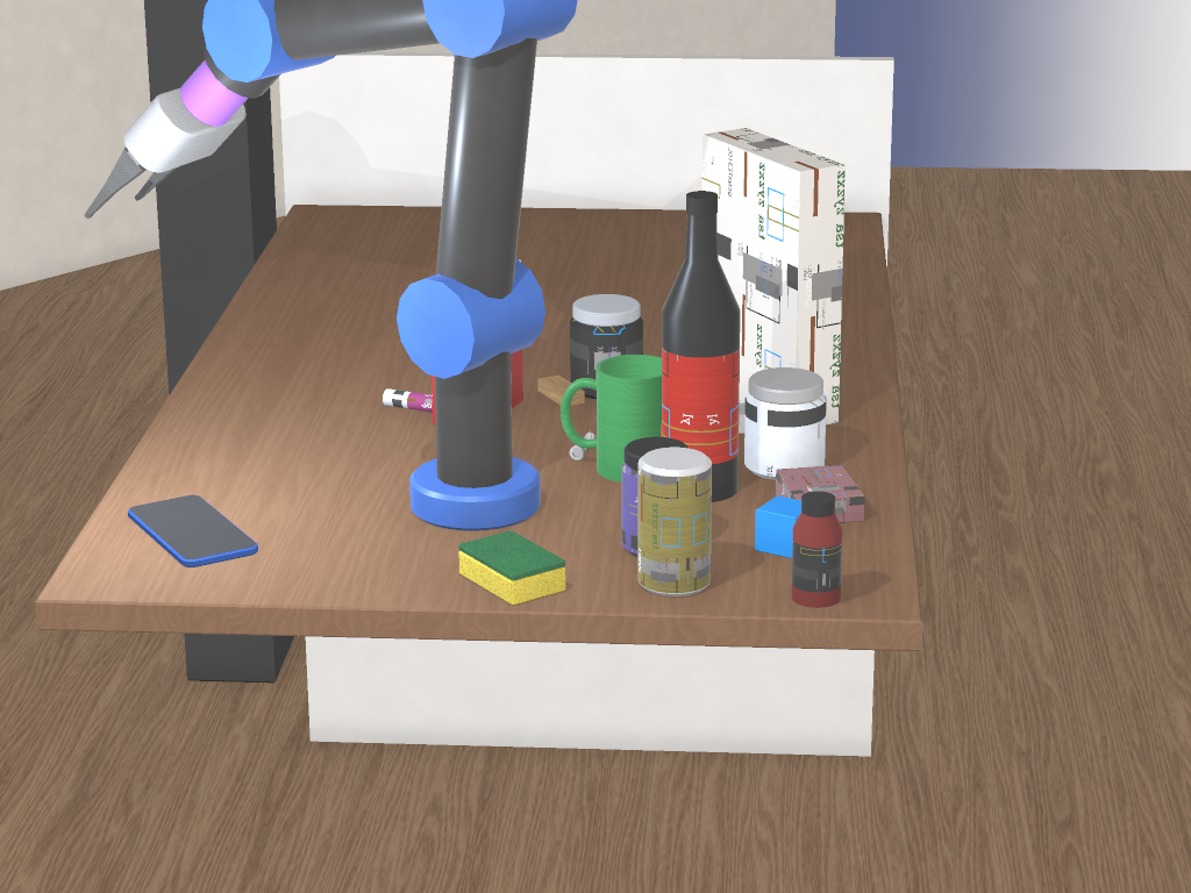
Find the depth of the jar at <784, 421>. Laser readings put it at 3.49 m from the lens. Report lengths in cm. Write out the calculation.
Distance from the camera ≈ 349.0 cm (as stated)
Answer: 349.0 cm
